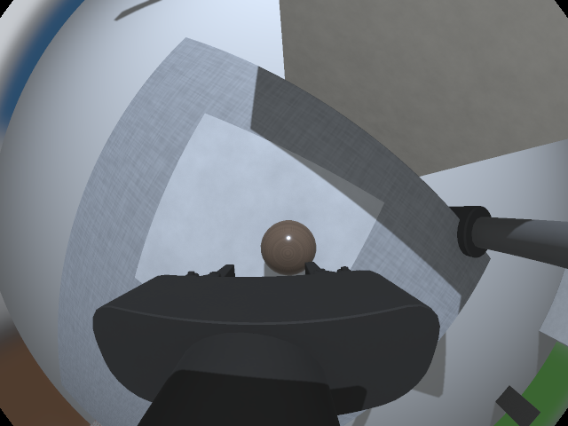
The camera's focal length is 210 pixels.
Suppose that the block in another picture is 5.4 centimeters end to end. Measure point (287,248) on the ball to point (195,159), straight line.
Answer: 19.1 centimeters
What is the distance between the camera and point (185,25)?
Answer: 90.8 centimeters
